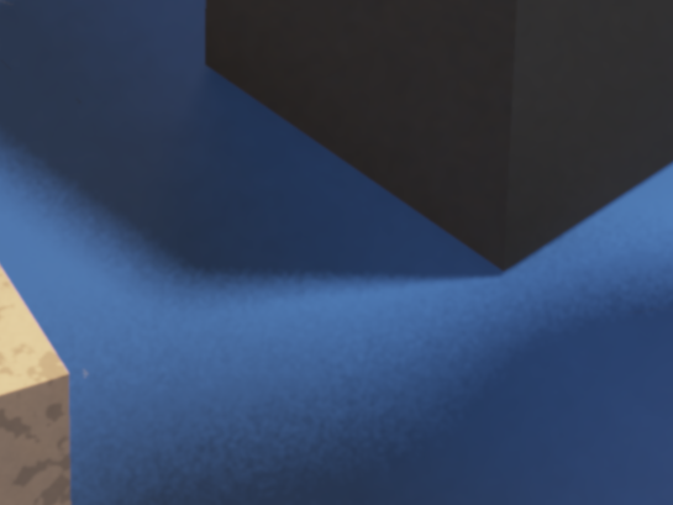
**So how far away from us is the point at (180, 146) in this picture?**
~86 centimetres.

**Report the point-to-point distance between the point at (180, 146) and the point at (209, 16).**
~2 centimetres.

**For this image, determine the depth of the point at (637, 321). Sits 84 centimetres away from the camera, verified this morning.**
84 centimetres.

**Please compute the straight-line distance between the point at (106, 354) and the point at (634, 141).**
~8.1 centimetres.

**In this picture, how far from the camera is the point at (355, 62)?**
~84.9 centimetres.

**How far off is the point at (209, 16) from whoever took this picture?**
~87.1 centimetres.

